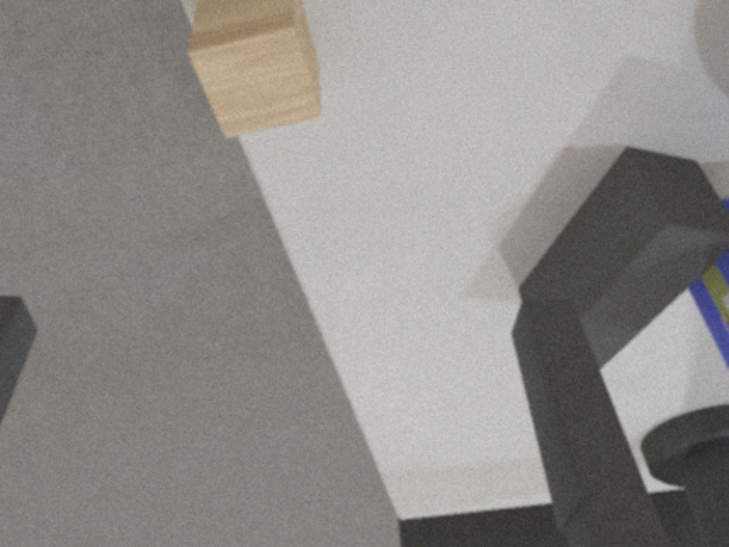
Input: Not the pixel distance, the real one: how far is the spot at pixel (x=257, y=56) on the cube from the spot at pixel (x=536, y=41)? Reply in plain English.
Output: The distance from the spot at pixel (x=257, y=56) on the cube to the spot at pixel (x=536, y=41) is 3.8 inches.
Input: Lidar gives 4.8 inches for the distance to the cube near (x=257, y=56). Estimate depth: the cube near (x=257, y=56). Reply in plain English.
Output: Measured from the camera, the cube near (x=257, y=56) is 4.8 inches away.
